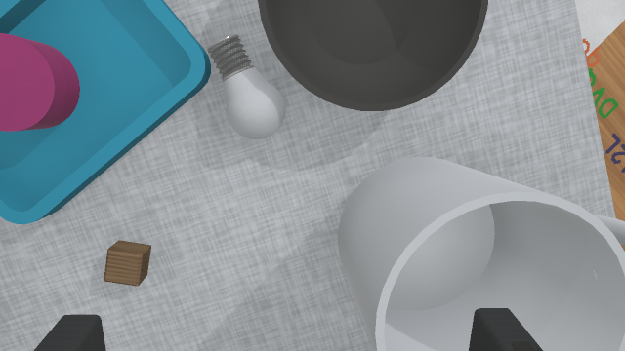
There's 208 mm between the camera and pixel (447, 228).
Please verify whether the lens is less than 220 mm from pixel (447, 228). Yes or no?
yes
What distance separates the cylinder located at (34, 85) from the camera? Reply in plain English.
That's 165 mm.
